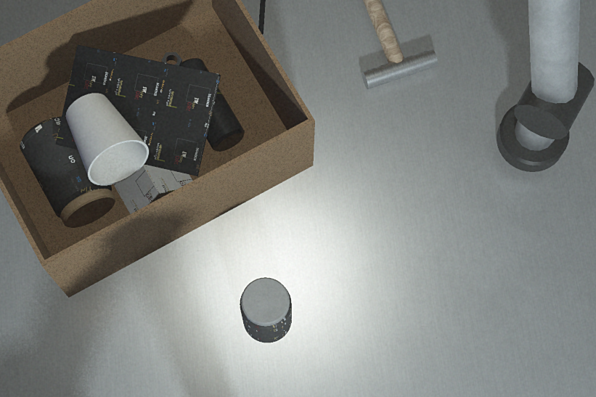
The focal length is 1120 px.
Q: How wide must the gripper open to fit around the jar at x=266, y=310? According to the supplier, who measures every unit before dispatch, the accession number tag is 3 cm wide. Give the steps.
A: Distance from the camera ≈ 146.1 cm
Edges: (240, 310), (291, 310)
Size in the image = 291 − 240 = 51 px
Real size = distance from the camera × size in the image / focal length = 146.1 × 51 / 1120 = 6.7 cm
